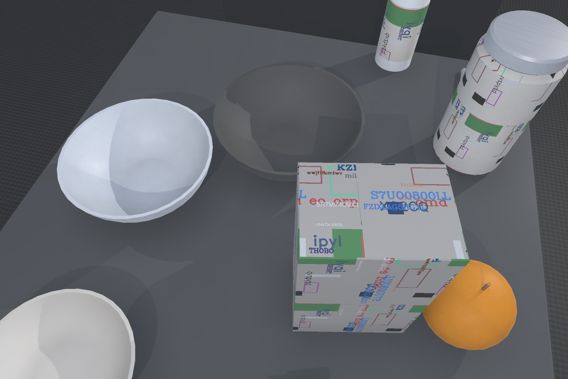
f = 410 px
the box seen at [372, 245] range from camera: 222 millimetres.
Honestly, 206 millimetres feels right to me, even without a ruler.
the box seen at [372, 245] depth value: 222 millimetres.
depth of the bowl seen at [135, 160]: 435 millimetres.
